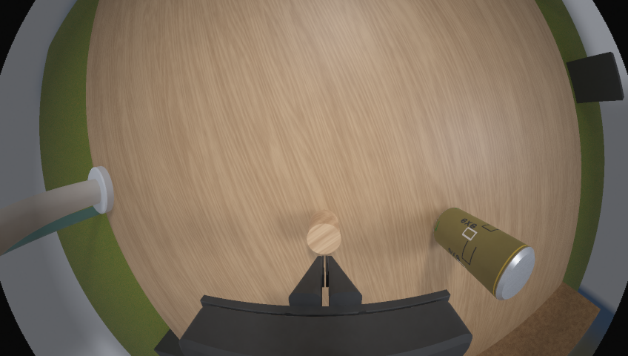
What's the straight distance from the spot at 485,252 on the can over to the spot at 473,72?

The straight-line distance between the spot at 485,252 on the can and the spot at 473,72 is 230 millimetres.

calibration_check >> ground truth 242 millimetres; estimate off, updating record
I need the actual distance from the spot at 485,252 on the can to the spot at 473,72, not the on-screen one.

The vector from the spot at 485,252 on the can to the spot at 473,72 has a length of 242 millimetres.

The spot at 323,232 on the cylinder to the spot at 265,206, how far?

The straight-line distance between the spot at 323,232 on the cylinder and the spot at 265,206 is 86 millimetres.

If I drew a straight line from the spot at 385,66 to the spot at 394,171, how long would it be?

Straight-line distance, the spot at 385,66 to the spot at 394,171: 129 millimetres.

